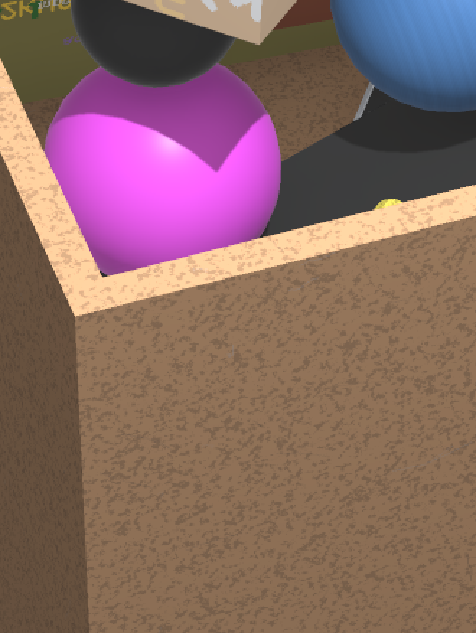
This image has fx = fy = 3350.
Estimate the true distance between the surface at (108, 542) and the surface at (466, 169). 9.6in
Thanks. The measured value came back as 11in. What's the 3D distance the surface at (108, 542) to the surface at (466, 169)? 11in
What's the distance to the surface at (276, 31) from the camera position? 40.1in
